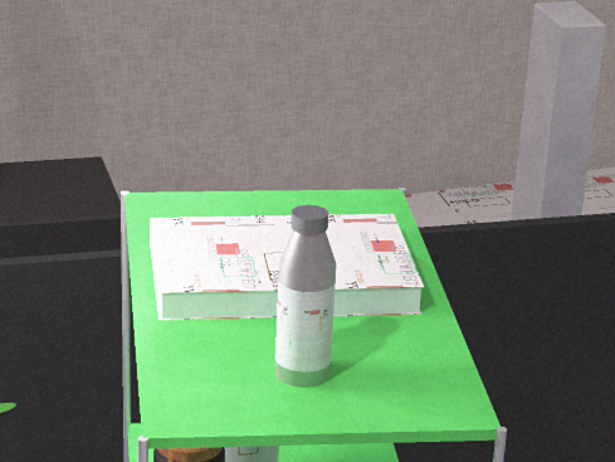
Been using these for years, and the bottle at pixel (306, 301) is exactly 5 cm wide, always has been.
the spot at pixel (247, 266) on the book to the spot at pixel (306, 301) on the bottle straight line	21 cm
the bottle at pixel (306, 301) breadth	5 cm
